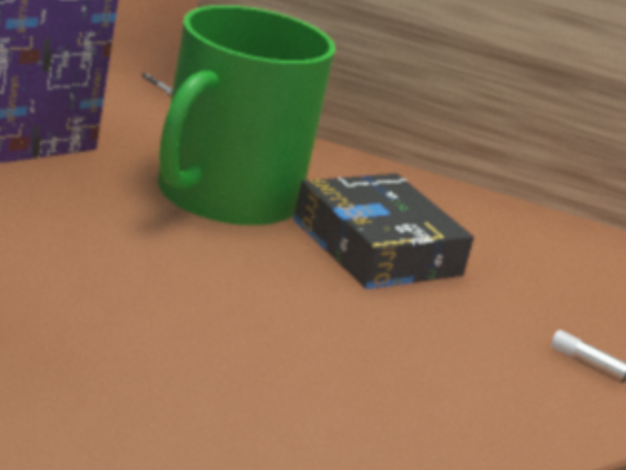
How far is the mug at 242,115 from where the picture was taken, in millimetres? 774 mm
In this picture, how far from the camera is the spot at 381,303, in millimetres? 757 mm
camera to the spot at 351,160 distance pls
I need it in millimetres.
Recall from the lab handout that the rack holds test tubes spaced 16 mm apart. 920 mm
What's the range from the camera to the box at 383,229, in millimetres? 775 mm
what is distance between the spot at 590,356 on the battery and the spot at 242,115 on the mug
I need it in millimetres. 233 mm
